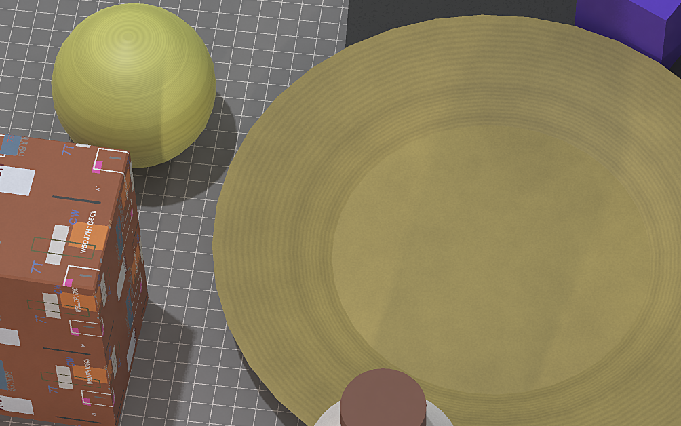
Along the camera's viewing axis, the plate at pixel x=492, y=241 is 1284 mm out.
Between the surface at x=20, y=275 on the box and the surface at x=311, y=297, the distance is 149 mm.
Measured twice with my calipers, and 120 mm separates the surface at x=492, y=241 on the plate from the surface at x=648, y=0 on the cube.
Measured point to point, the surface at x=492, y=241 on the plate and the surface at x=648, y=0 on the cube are 120 mm apart.
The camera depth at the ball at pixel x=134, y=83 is 1282 mm.
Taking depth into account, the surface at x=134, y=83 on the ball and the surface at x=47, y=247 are 119 mm apart.
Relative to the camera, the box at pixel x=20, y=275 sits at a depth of 1178 mm.
